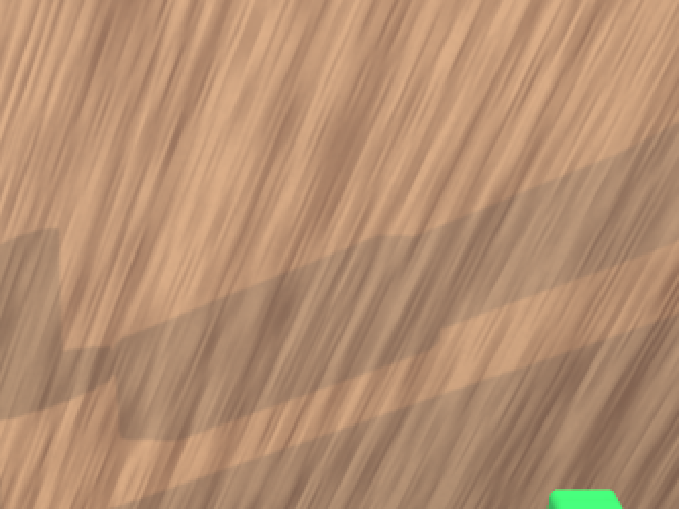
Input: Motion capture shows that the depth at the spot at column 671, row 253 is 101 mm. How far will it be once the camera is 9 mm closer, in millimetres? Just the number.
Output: 92
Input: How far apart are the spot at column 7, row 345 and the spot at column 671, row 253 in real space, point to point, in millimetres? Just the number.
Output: 79
